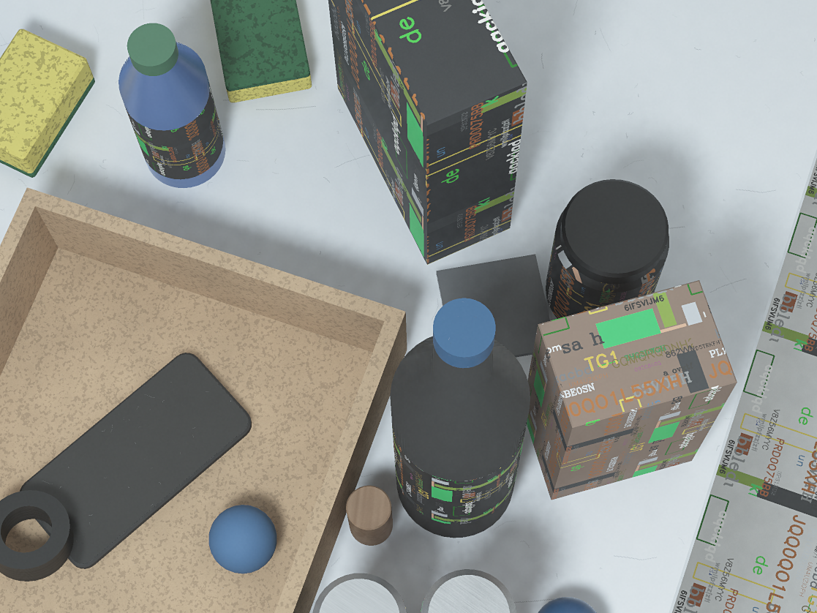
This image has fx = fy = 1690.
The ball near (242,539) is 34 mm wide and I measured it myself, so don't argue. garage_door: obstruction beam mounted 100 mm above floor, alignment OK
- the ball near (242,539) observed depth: 838 mm
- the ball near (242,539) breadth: 34 mm
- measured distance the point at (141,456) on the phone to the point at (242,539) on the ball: 81 mm
